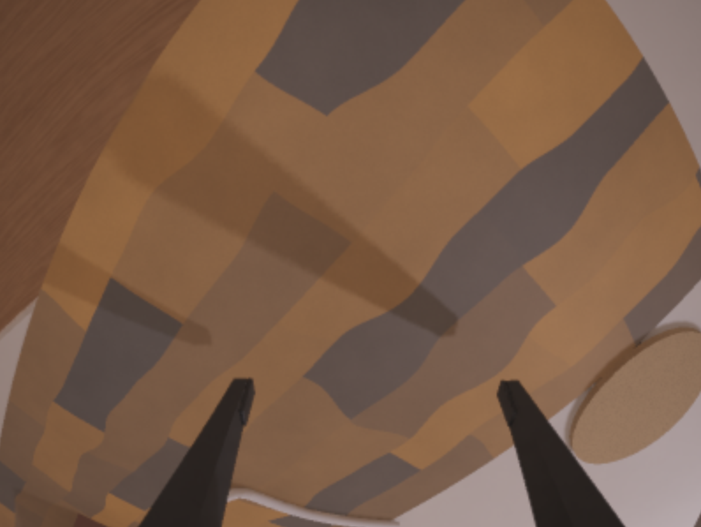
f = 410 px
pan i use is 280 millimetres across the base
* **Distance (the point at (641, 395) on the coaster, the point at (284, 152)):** 196 millimetres
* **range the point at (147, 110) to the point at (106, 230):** 43 millimetres
